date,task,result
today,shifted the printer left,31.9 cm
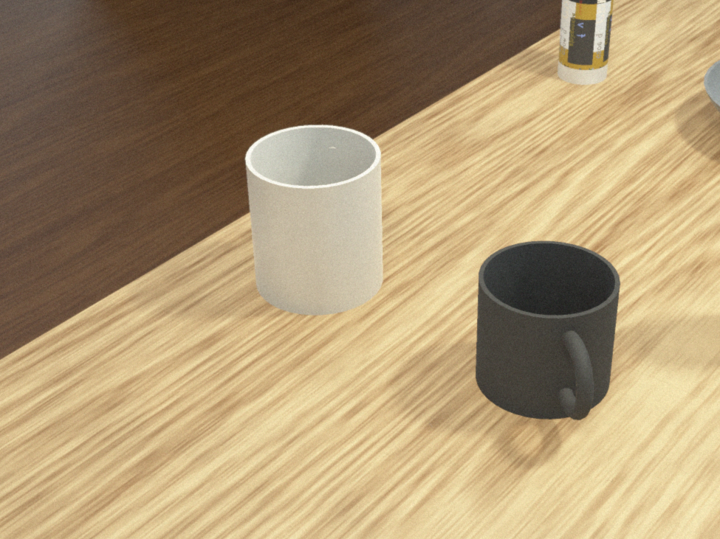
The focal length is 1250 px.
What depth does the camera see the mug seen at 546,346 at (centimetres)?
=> 73.6 cm
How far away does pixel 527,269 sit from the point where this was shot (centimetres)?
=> 80.4 cm
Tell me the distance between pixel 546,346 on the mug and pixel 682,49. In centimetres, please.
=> 60.7 cm
